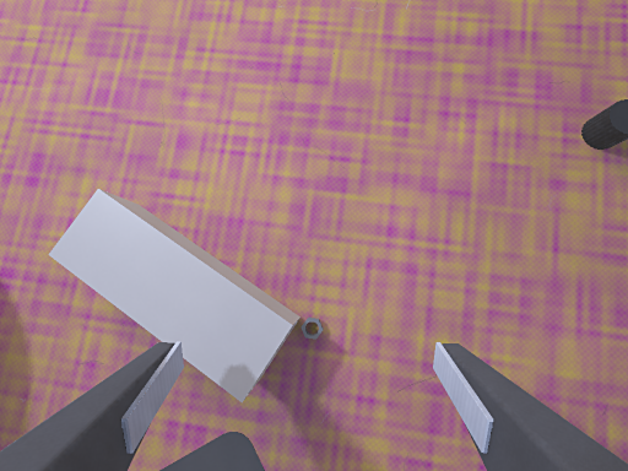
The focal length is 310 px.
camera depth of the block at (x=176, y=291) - 5.4 in
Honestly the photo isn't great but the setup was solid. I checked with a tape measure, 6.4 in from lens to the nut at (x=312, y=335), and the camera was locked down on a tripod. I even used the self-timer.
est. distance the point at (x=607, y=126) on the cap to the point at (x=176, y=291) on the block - 9 in
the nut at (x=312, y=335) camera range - 6.4 in
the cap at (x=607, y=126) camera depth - 6.2 in
